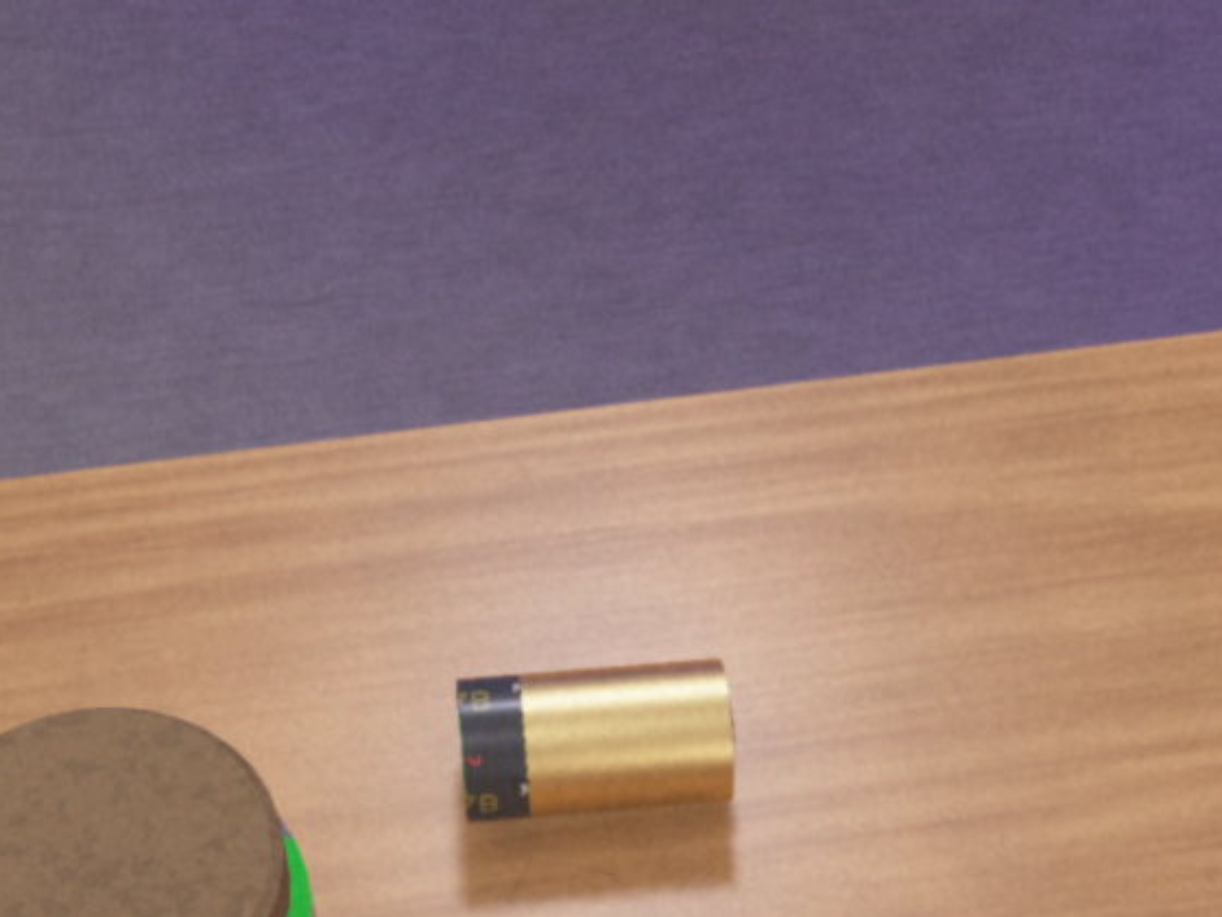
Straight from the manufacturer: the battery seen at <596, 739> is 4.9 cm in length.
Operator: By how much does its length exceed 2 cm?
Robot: Going by the figure you gave, it's 2.9 cm.
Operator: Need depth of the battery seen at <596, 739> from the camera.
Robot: 44.2 cm.
